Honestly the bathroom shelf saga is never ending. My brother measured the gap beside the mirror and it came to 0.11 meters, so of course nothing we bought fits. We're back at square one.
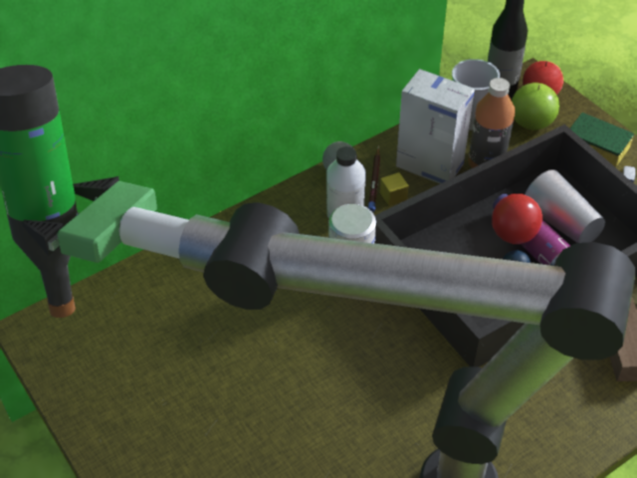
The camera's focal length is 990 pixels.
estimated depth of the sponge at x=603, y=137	1.65 meters
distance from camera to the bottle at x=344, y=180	1.5 meters
